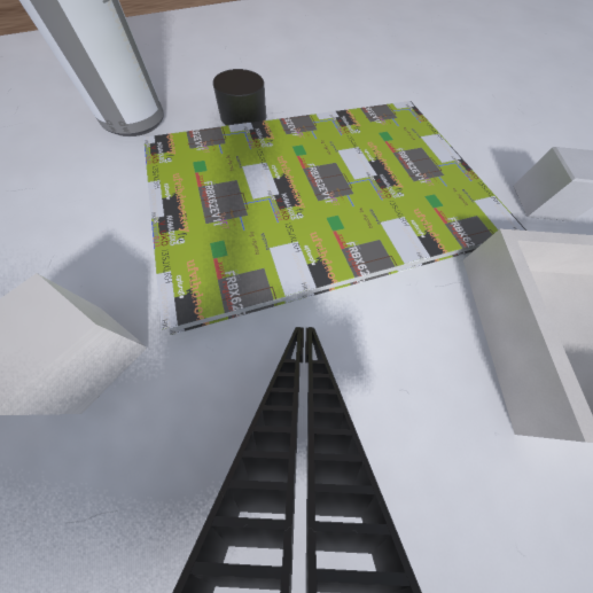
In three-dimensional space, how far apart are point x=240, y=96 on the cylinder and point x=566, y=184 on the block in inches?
Estimated: 9.6 in.

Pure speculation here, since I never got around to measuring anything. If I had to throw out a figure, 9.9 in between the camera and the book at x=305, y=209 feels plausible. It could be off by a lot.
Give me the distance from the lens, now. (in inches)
Maybe 6.5 in.

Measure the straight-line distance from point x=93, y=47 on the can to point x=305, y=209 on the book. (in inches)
Straight line: 6.6 in.

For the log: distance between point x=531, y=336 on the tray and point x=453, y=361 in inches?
About 1.4 in apart.

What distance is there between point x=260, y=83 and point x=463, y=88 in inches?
About 9.2 in, straight-line.

